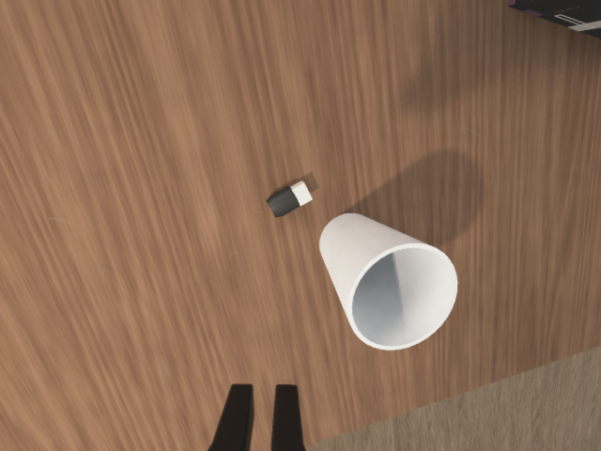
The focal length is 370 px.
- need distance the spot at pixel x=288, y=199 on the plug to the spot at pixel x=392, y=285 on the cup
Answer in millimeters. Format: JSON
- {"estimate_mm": 113}
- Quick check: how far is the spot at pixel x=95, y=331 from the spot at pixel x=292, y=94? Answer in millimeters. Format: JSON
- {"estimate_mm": 260}
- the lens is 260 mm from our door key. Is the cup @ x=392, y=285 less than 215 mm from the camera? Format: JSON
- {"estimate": false}
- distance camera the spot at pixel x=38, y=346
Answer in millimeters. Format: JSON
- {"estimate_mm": 313}
